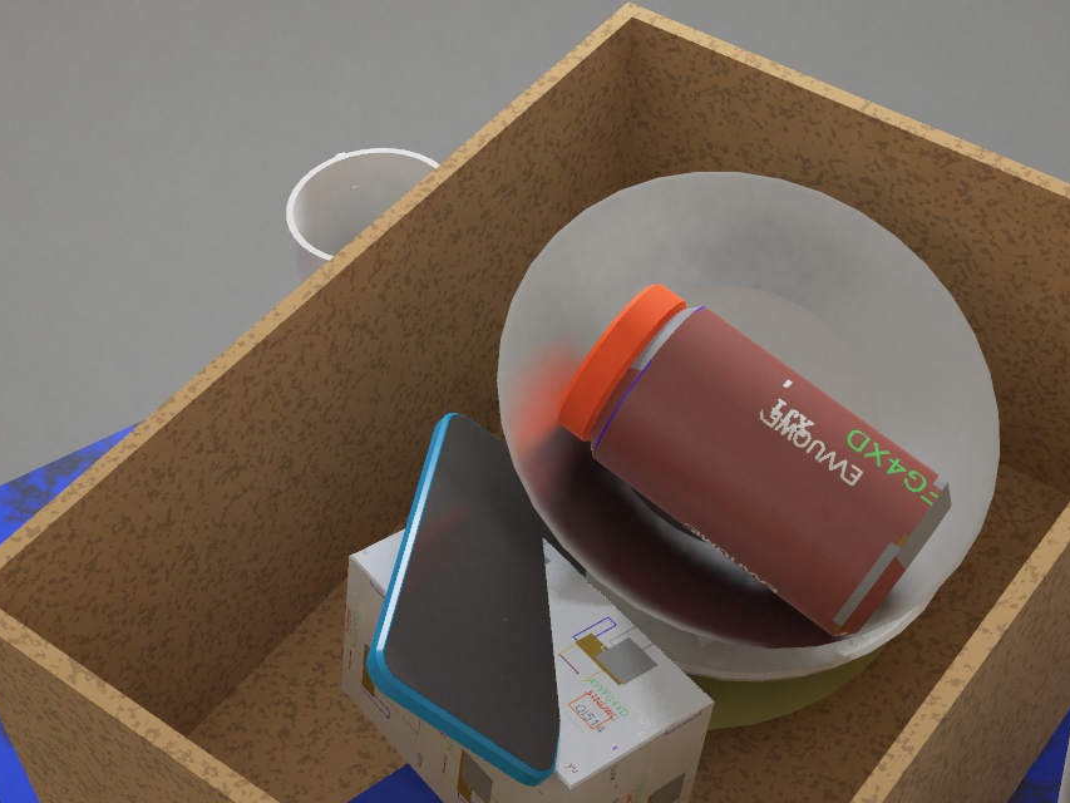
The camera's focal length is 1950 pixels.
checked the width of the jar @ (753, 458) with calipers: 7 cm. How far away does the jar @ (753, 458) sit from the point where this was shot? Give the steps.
Real size = 7.0 cm (from the question)
Edges: (695, 532), (806, 380)
Apparent size = √((806 - 695)² + (532 - 380)²) = 188 px
Depth = focal length × real size / apparent size = 1950 × 7.0 / 188 = 72.6 cm
